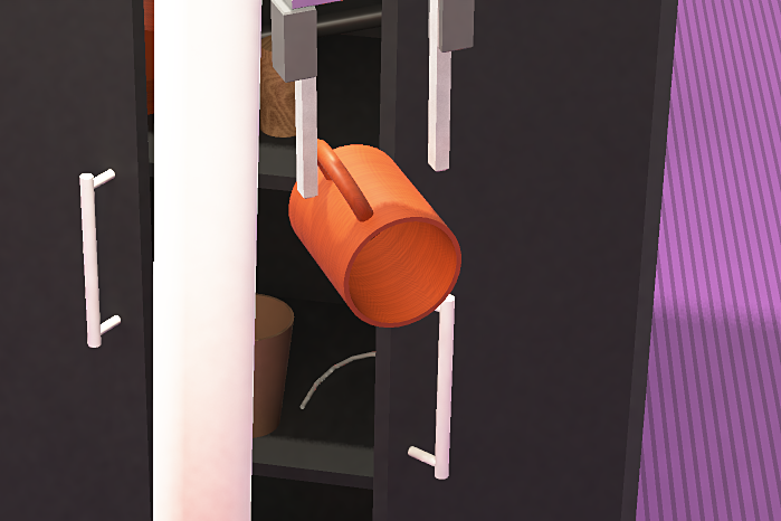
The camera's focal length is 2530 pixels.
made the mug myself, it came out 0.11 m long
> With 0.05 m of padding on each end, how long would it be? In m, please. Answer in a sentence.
That comes to 0.21 m.
